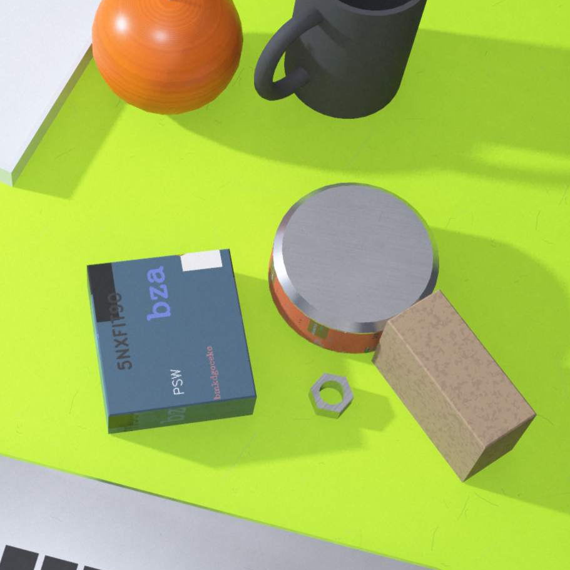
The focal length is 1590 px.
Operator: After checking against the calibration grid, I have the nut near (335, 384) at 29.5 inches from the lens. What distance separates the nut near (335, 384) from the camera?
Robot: 29.5 inches.
